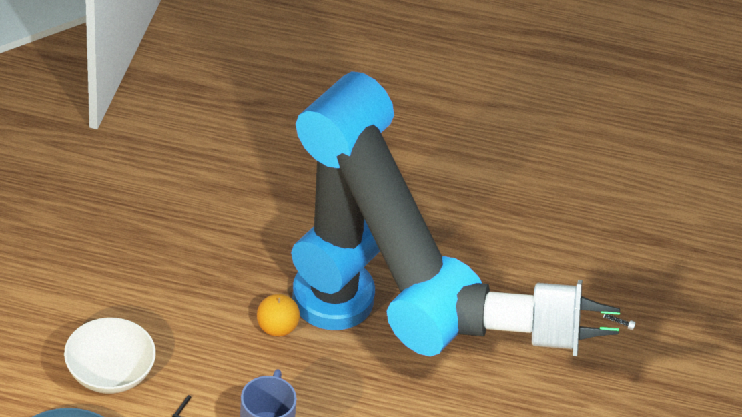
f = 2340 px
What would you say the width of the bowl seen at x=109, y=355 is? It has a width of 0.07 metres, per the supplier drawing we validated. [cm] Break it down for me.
Real size ≈ 7.0 cm (as stated)
So the width is 7.0 cm.
